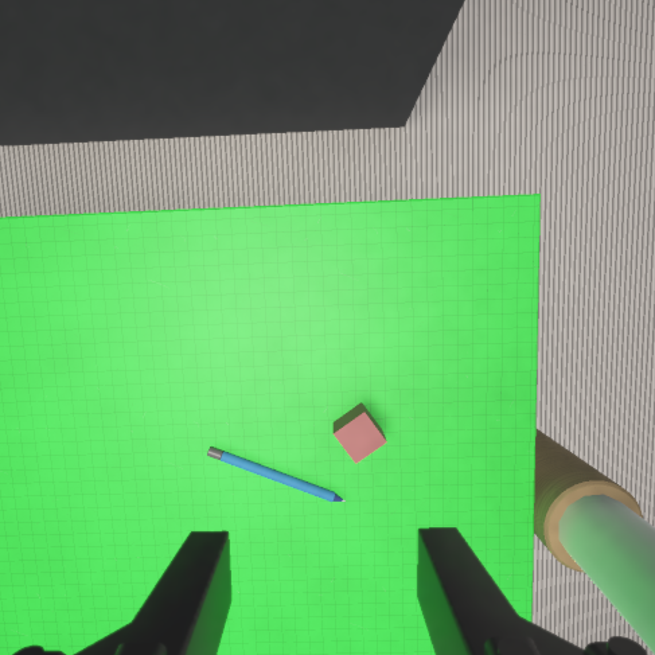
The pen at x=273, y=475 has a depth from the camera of 42 centimeters.
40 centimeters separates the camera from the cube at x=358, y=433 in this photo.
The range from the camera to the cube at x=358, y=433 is 40 centimeters.
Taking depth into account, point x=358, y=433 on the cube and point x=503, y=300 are 18 centimeters apart.
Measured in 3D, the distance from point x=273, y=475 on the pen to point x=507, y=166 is 105 centimeters.
